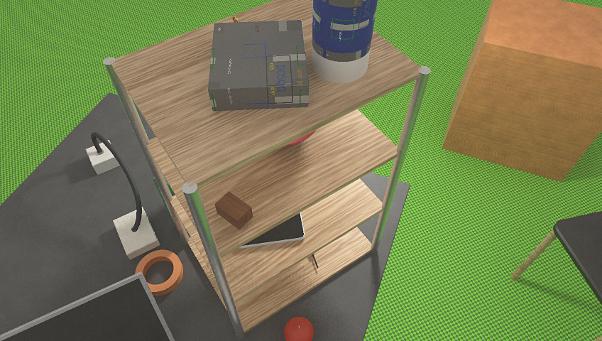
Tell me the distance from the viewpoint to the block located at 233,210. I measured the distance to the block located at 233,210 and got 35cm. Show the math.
Distance from the camera = 35.0 cm (from the question)
There's nothing to calculate: the depth is 35.0 cm.
